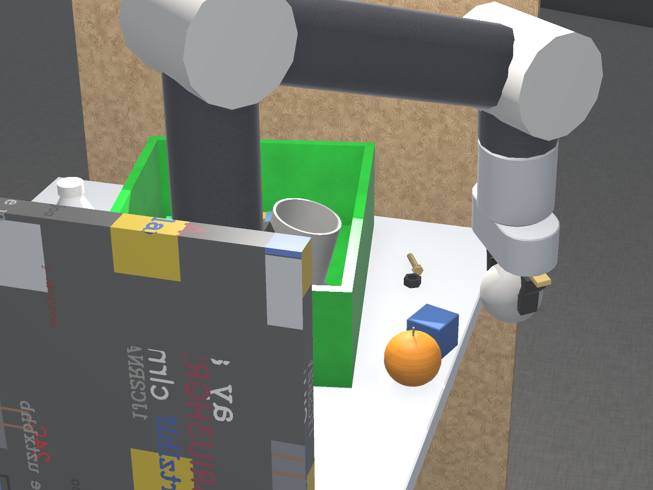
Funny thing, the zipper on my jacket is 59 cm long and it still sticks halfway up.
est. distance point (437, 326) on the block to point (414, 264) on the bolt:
21 cm
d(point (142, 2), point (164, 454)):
34 cm
